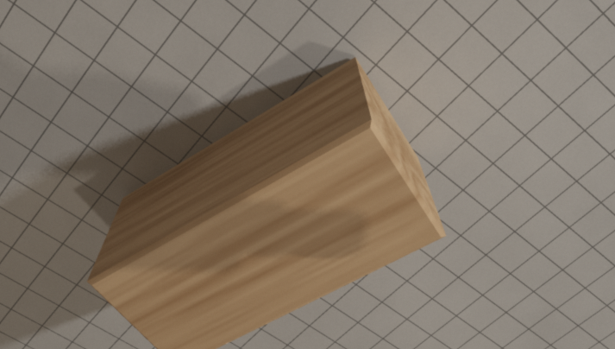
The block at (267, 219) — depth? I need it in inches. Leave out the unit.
6.6

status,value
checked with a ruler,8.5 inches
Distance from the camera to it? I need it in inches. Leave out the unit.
8.5

